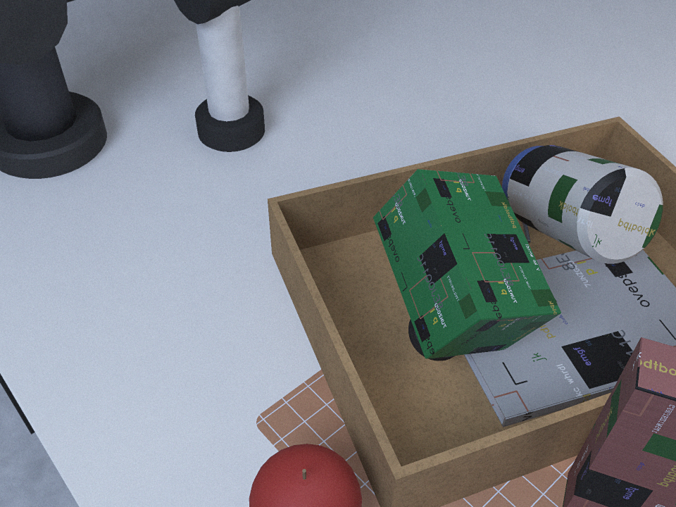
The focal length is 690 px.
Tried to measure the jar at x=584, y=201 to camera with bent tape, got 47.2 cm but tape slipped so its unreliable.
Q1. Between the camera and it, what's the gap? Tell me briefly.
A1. About 58.8 cm.

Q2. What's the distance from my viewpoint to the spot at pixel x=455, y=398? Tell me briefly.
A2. The spot at pixel x=455, y=398 sits about 59 cm away.

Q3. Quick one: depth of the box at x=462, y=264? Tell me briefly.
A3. About 52.4 cm.

